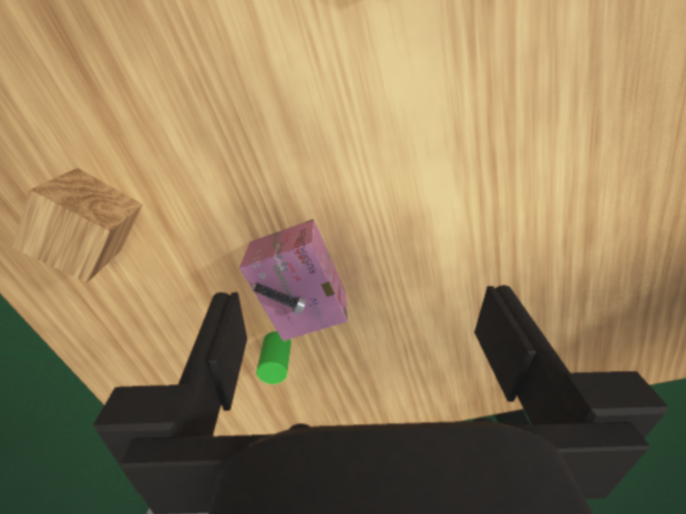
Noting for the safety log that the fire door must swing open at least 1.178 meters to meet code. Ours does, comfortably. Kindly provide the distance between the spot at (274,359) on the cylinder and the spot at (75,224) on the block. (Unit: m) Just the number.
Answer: 0.173
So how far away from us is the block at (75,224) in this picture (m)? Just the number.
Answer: 0.227
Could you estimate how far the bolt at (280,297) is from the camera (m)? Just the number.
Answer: 0.256
